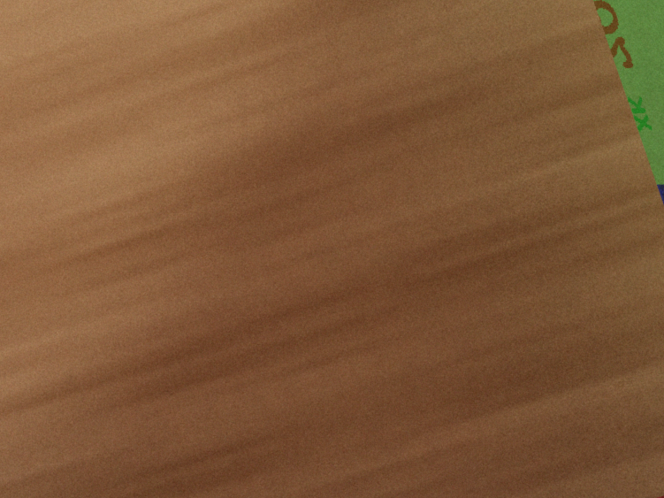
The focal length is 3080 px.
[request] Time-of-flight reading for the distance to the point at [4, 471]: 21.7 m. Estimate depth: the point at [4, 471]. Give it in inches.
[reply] 21.7 m can't be right. It looks like about 21.7 inches.
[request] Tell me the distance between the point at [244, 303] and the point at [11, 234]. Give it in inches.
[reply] 1.7 inches
